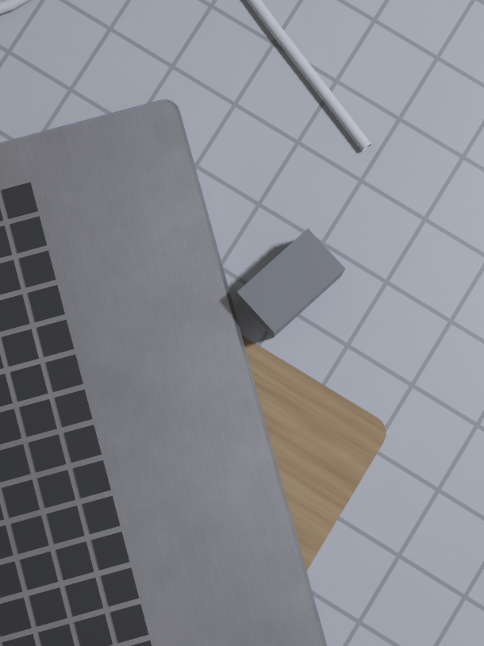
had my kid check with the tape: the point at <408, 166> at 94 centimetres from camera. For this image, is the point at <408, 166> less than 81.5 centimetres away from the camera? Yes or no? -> No.
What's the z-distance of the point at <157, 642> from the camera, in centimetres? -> 88.7
